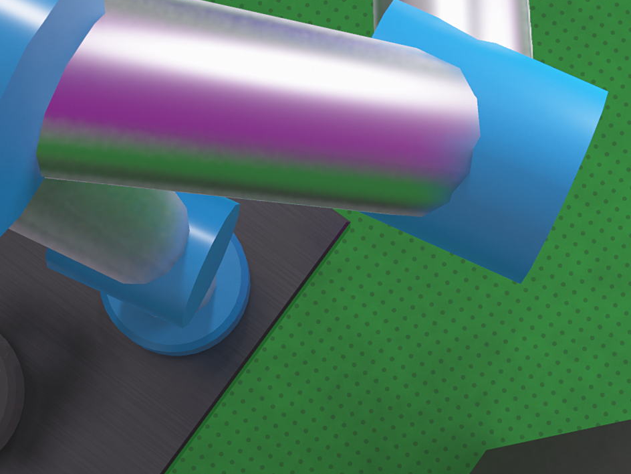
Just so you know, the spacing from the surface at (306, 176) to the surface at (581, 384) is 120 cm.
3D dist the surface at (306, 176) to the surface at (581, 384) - 120 cm
